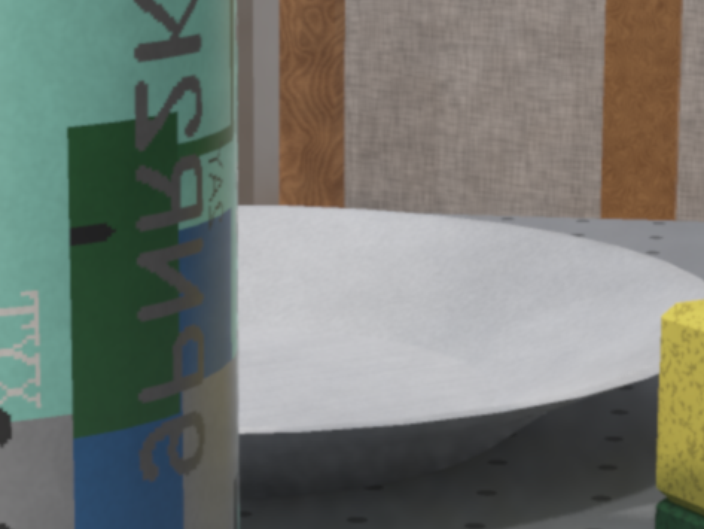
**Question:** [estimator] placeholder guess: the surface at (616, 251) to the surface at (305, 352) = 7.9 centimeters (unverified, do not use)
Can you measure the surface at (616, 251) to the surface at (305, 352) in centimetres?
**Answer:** Measured point to point, the surface at (616, 251) and the surface at (305, 352) are 6.2 cm apart.

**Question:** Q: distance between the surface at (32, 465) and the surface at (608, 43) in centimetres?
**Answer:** As the crow flies, the surface at (32, 465) to the surface at (608, 43) is 213.6 cm.

